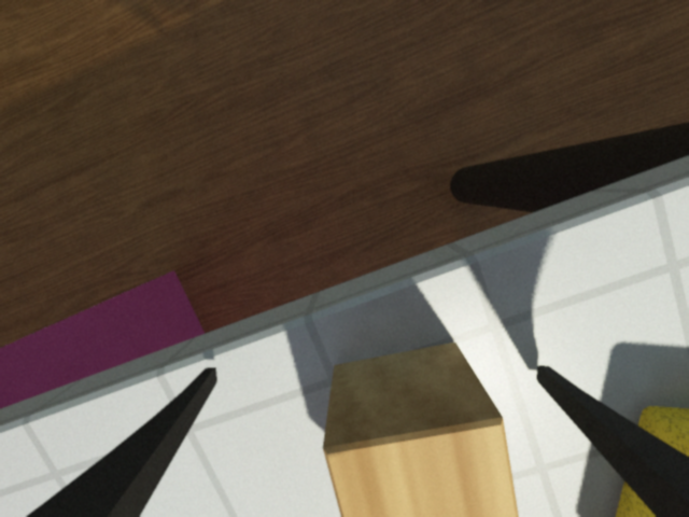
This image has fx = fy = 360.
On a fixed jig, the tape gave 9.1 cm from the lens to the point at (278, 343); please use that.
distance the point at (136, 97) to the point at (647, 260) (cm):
80
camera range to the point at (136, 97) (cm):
66.5
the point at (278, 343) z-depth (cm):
9.1
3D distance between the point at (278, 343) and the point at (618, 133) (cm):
79.3
